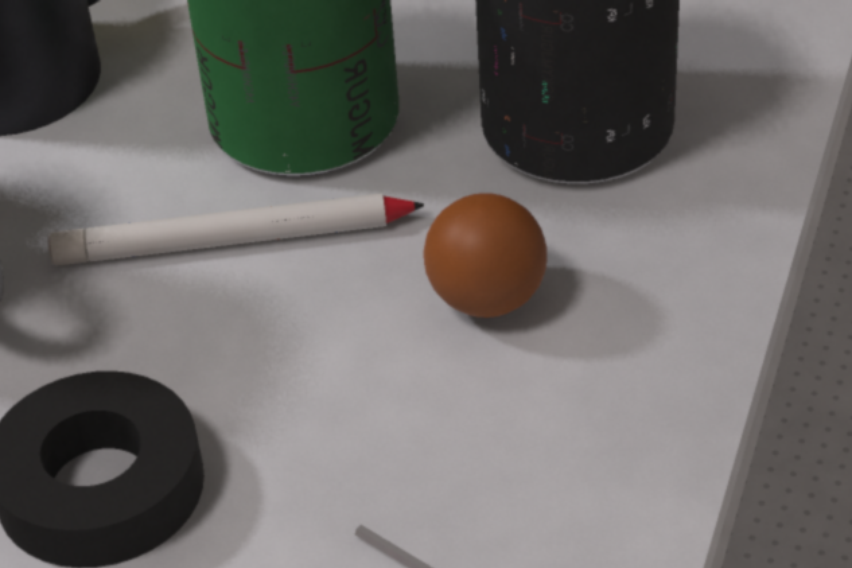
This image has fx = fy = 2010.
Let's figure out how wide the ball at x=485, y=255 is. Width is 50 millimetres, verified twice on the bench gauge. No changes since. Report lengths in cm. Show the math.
True size ≈ 5.0 cm, as given
No estimate is needed, so the answer is 5.0 cm.
